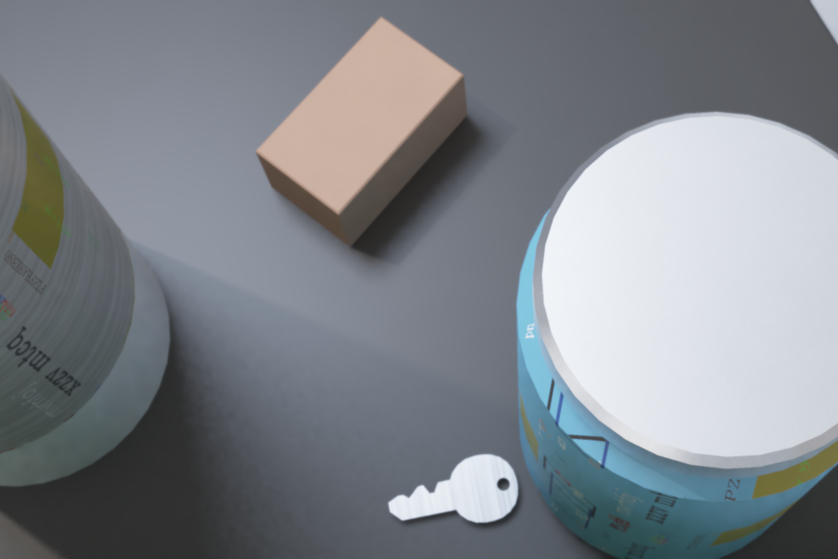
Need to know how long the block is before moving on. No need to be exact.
Approx. 6cm
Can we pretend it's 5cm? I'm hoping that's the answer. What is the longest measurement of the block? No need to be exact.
Approx. 6cm
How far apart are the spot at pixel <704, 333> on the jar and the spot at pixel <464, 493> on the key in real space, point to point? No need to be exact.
Approx. 14cm
